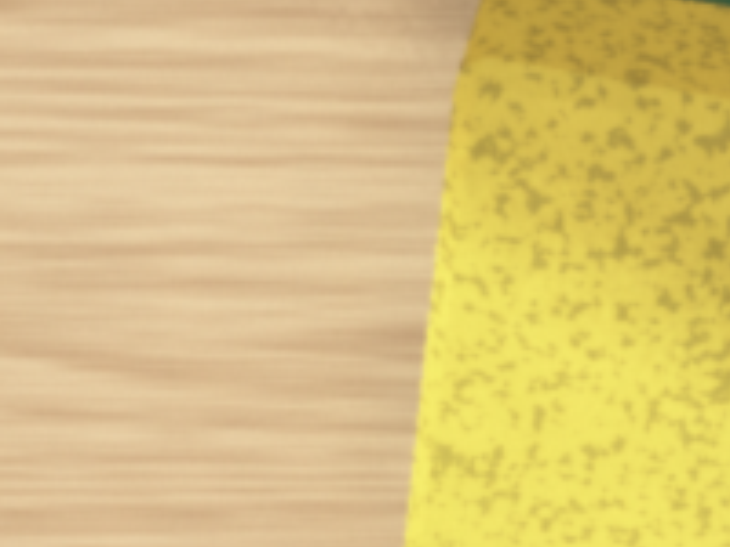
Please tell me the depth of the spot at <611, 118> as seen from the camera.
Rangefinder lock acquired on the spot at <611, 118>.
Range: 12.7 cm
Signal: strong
12.7 cm.

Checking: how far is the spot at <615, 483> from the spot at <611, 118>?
4 cm.

